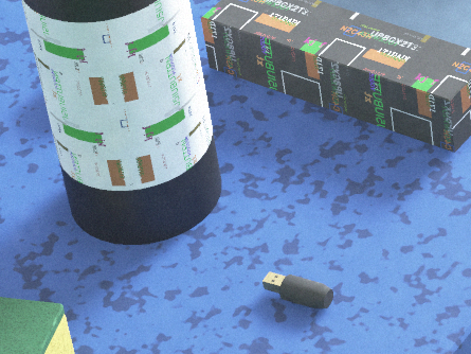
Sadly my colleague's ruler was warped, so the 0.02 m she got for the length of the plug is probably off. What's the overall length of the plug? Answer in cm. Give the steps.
Depth ≈ 129.7 cm
Edges: (263, 279), (332, 300)
Size in pixels = sqrt((332 - 263)^2 + (300 - 279)^2) = 72 px
Focal length ≈ 2420 px
Actual size = depth * size in pixels / focal length = 129.7 * 72 / 2420 = 3.9 cm
